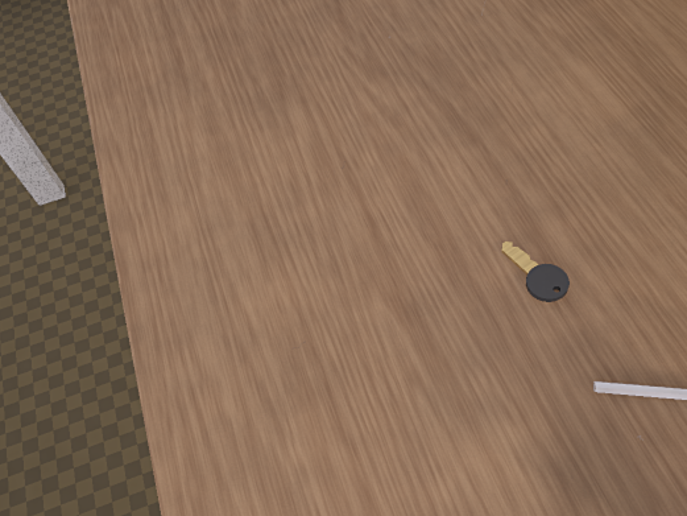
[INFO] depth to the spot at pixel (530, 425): 339 mm
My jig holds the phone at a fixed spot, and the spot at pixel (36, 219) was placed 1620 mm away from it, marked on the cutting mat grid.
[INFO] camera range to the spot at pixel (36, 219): 1620 mm
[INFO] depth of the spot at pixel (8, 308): 1482 mm
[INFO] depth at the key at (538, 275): 366 mm
